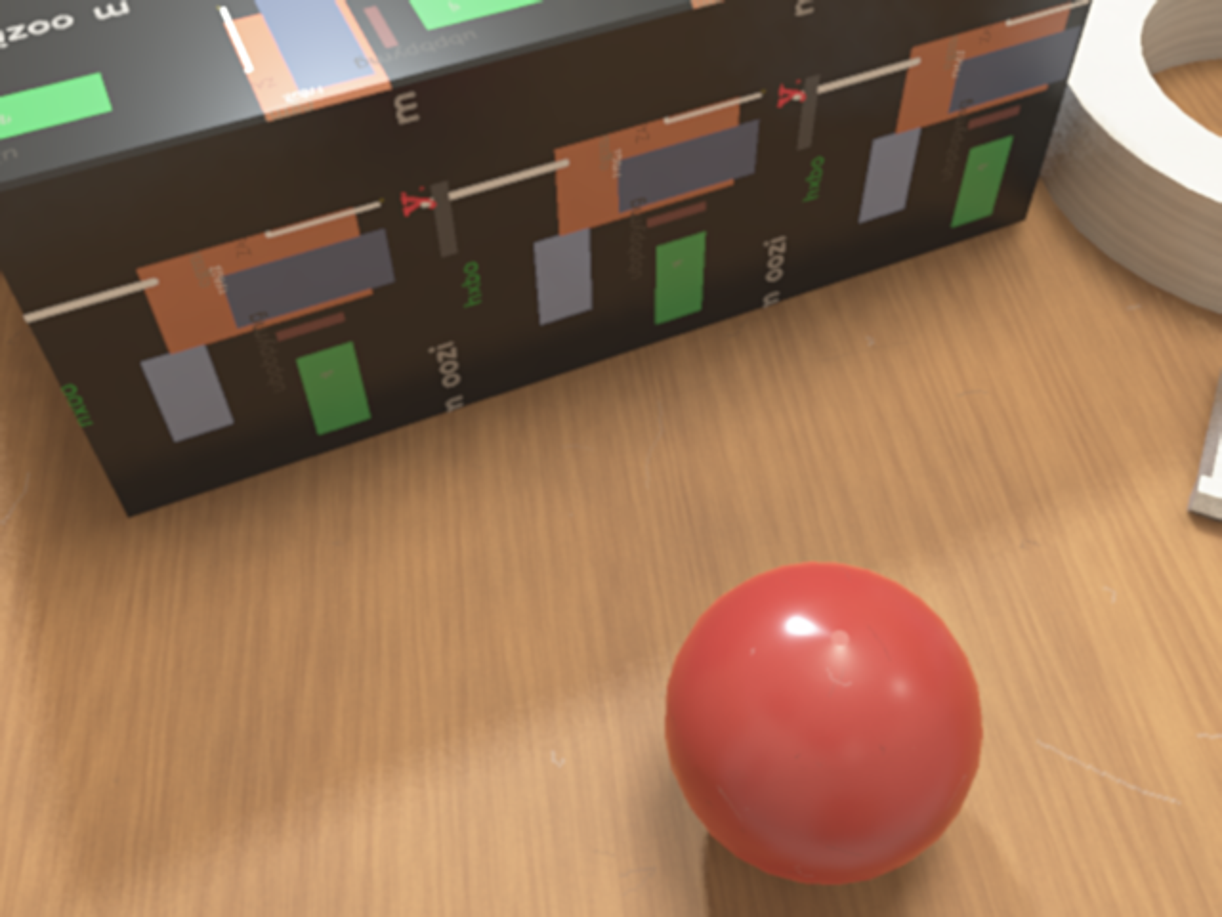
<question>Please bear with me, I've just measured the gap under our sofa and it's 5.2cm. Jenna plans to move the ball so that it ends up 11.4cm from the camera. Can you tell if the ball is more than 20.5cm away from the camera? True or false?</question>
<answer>false</answer>
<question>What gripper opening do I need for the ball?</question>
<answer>That'd be about 4.1cm.</answer>
